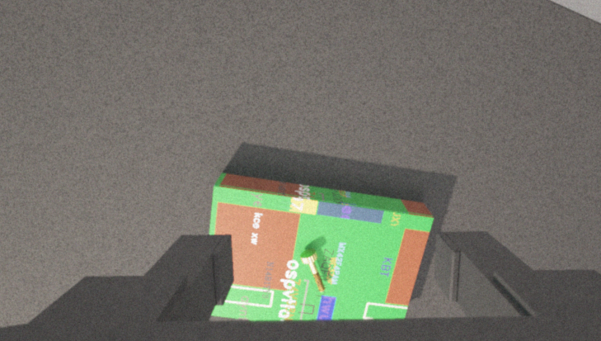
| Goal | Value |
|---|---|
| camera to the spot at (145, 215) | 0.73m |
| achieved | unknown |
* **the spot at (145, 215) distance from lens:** 0.36m
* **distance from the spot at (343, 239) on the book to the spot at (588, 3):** 0.997m
